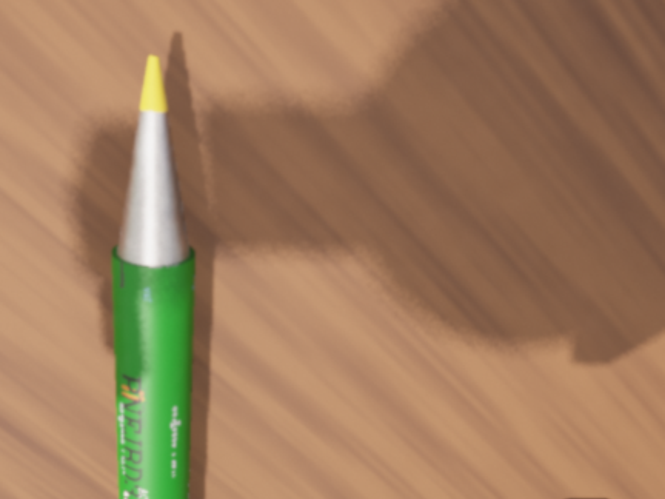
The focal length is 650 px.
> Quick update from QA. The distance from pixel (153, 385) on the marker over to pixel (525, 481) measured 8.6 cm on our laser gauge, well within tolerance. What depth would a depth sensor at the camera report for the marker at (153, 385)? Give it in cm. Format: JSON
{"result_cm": 11.7}
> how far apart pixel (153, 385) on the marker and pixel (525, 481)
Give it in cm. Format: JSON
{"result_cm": 8.6}
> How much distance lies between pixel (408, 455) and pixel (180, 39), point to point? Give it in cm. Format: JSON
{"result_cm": 9.6}
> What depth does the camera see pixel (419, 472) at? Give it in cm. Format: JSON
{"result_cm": 14.4}
